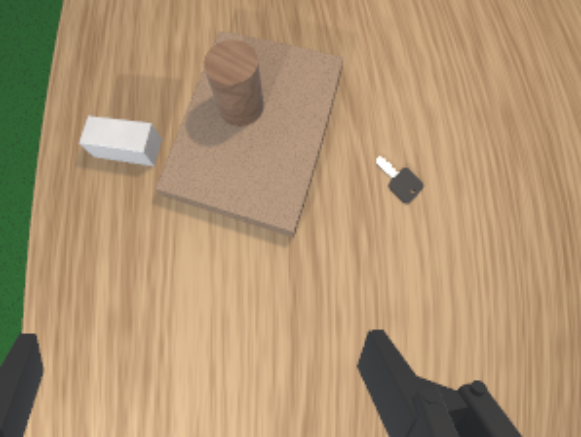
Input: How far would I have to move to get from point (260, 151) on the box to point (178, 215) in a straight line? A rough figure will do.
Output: 4in
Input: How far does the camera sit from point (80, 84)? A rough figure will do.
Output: 16in
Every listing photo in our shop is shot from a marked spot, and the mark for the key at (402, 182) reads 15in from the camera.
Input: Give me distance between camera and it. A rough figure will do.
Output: 15in
